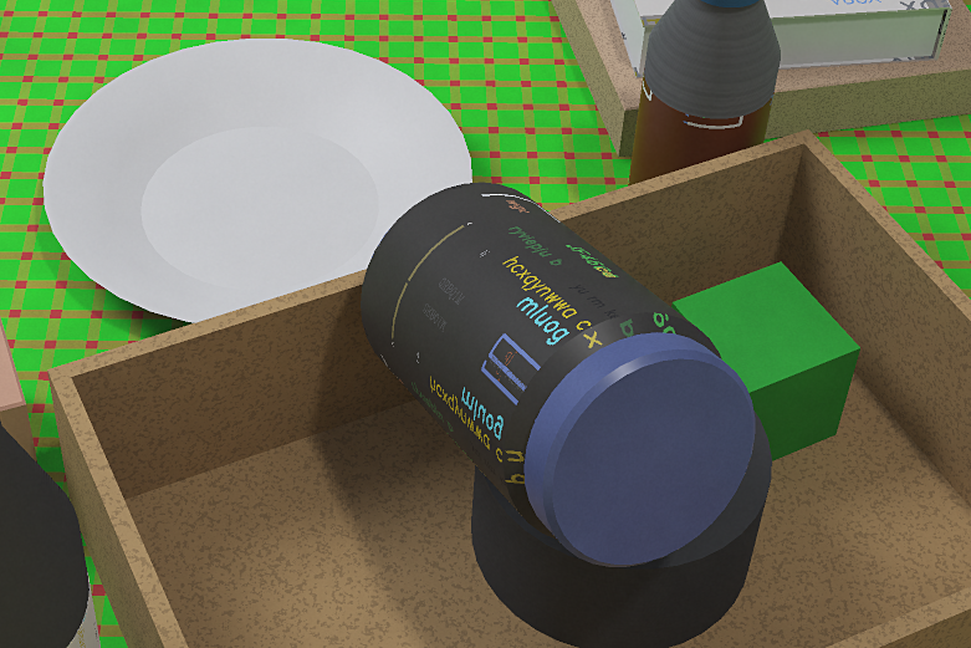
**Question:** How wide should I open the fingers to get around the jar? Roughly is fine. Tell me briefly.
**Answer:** 7 cm wide.

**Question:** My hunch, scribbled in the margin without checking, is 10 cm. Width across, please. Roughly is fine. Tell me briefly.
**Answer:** 7 cm or so.

